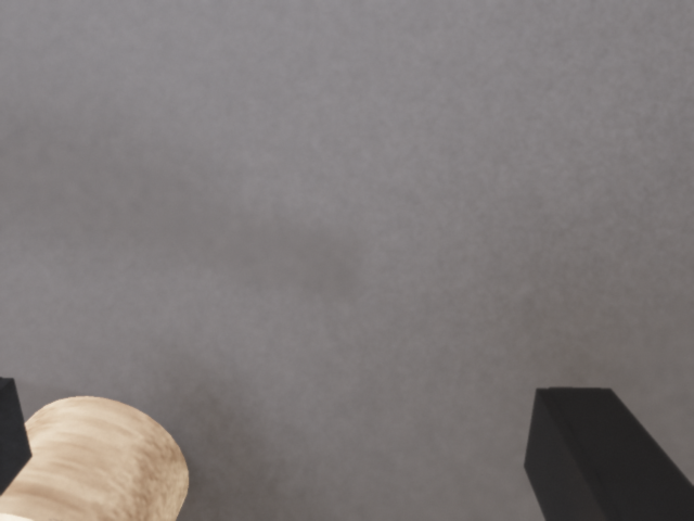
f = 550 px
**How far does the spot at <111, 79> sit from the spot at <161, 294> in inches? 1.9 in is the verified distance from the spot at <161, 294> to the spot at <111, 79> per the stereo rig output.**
1.9 in

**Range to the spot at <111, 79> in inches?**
About 4.4 in

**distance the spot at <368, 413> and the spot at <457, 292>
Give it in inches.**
About 1.5 in

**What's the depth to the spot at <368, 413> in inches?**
About 5.4 in

